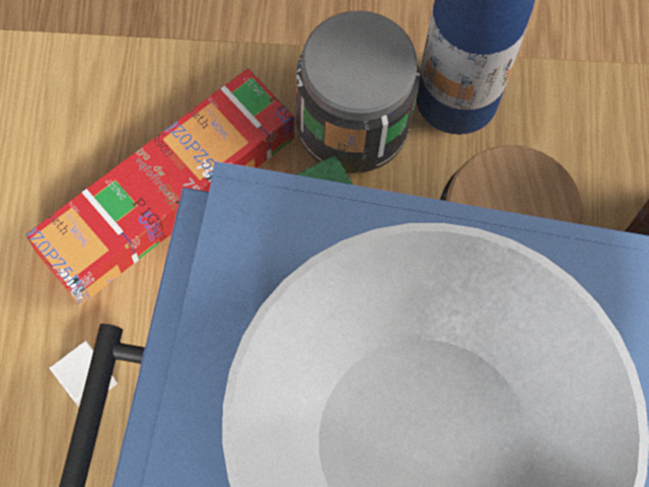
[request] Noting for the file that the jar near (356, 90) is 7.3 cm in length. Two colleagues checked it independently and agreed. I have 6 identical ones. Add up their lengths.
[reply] That comes to 43.8 cm.
